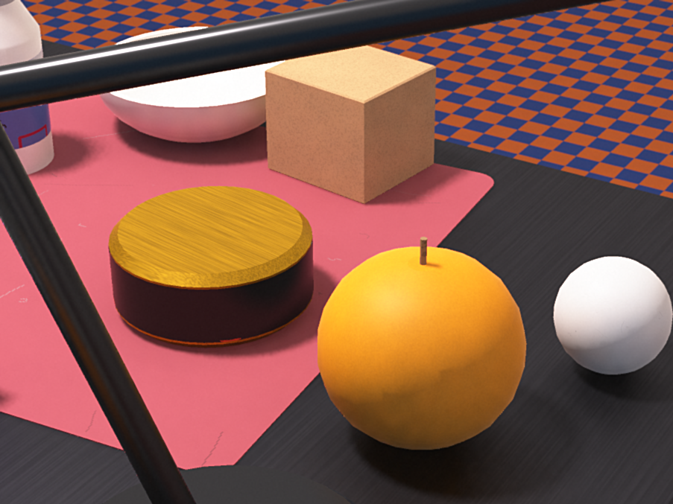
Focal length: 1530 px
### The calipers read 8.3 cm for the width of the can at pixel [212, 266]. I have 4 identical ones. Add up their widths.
33.2 cm

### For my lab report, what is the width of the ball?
Approx. 4.6 cm

